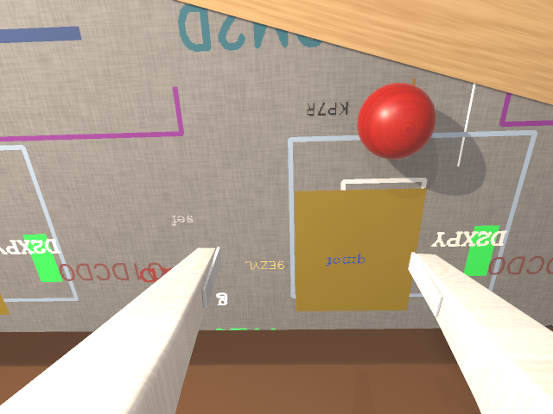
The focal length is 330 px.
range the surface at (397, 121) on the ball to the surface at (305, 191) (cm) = 8.2
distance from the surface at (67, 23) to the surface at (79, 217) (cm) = 12.9
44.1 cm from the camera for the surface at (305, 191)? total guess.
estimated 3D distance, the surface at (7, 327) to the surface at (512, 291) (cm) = 42.8
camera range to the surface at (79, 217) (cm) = 24.6
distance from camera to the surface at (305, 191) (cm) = 23.3
